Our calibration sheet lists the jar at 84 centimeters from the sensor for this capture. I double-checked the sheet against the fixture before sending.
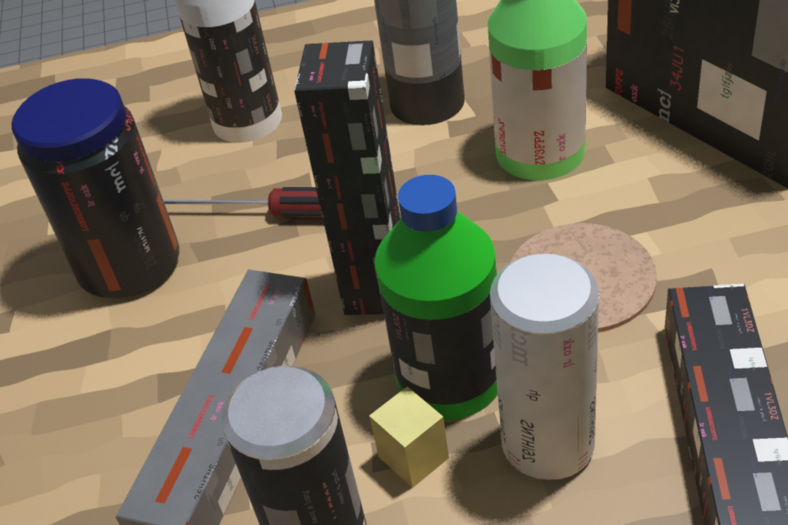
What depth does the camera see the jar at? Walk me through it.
Depth ≈ 84.0 cm (given)
No estimate is needed, so the answer is 84.0 cm.
